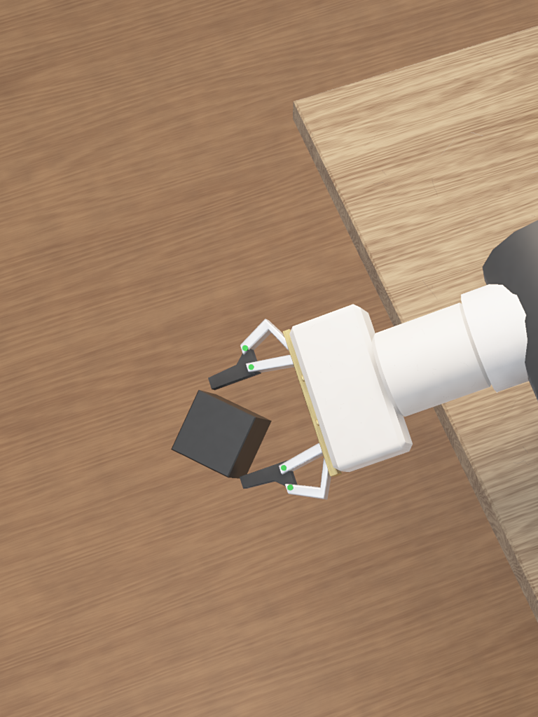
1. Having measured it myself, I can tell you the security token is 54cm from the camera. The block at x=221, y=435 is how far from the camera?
112cm.
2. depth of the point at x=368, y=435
109cm.
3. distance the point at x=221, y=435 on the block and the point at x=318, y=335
10cm.
